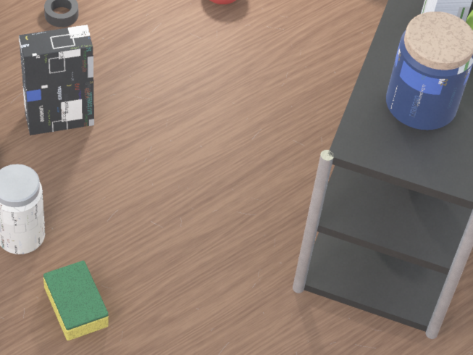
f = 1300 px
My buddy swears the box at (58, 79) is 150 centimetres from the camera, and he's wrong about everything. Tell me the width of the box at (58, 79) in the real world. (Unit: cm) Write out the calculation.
Depth ≈ 175.4 cm
Endpoints: (22, 83), (92, 77)
Apparent span = √((92 − 22)² + (83 − 77)²) = 70 px
Physical span = depth × apparent span ÷ focal length = 175.4 × 70 ÷ 1300 = 9.4 cm
